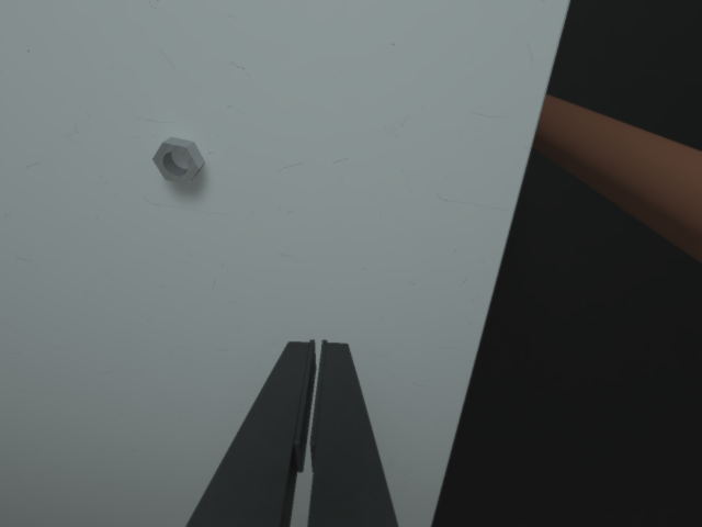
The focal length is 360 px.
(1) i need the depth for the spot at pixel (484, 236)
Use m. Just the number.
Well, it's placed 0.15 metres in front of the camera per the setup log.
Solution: 0.15
